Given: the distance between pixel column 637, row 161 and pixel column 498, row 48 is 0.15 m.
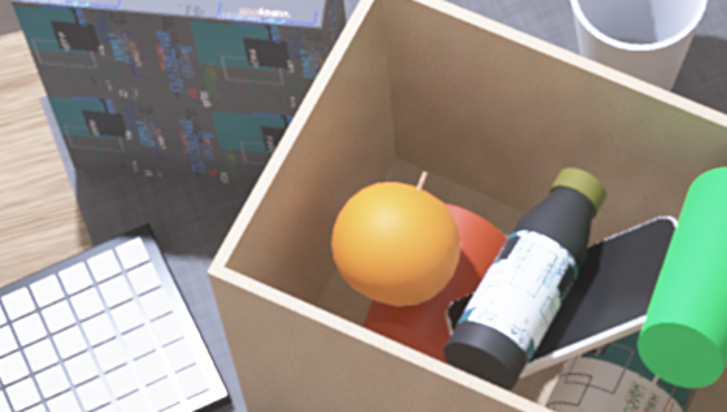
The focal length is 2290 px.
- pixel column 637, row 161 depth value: 1.77 m
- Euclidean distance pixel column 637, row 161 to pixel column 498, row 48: 0.15 m
